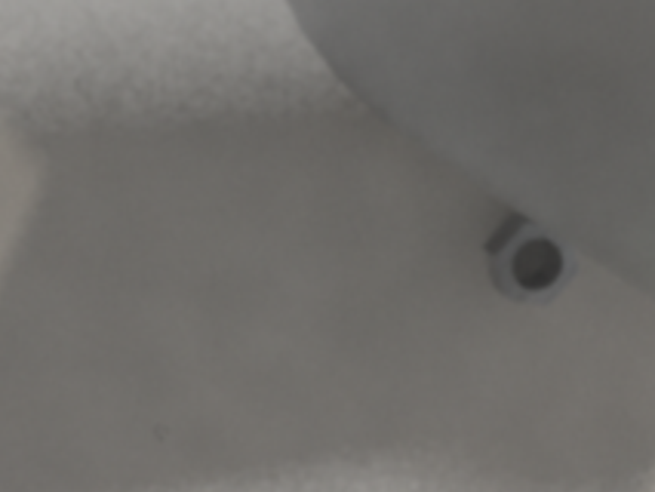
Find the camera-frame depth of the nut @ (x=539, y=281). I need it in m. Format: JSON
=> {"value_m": 0.131}
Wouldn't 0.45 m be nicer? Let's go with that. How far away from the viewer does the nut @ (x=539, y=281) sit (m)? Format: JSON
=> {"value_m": 0.131}
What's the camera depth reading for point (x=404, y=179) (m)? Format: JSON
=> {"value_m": 0.127}
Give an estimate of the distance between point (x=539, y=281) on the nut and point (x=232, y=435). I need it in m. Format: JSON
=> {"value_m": 0.041}
